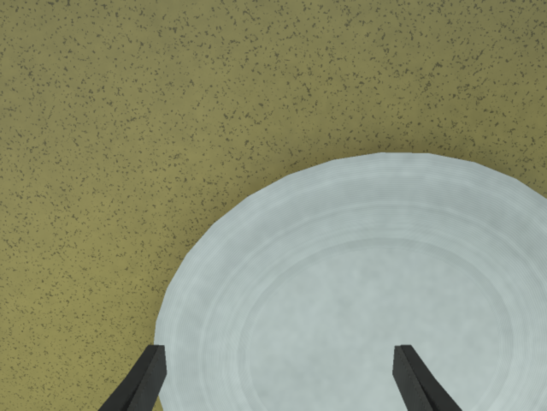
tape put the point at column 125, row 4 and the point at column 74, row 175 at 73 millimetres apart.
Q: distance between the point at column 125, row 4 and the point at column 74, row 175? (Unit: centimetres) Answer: 7.3 cm.
